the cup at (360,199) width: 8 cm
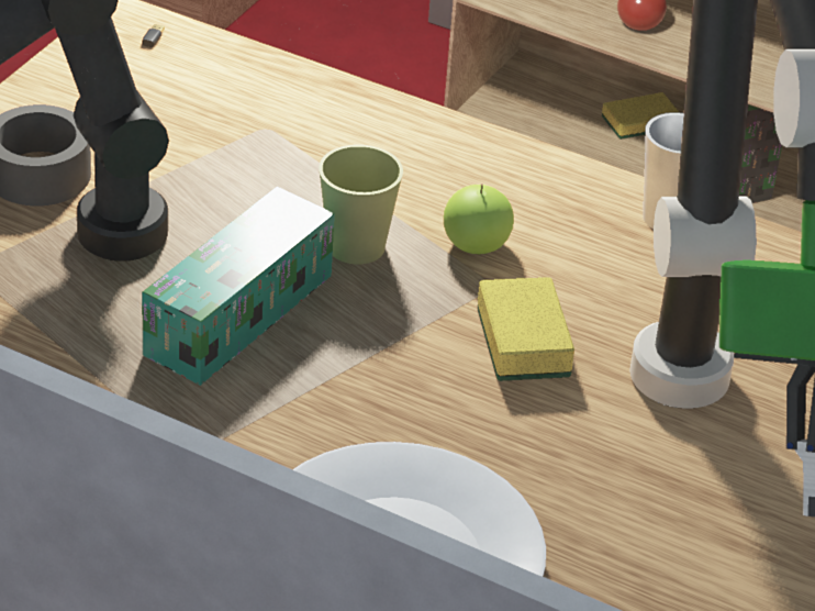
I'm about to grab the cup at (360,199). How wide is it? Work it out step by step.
True span = 8.0 cm (from the question)
No estimate is needed, so the answer is 8.0 cm.
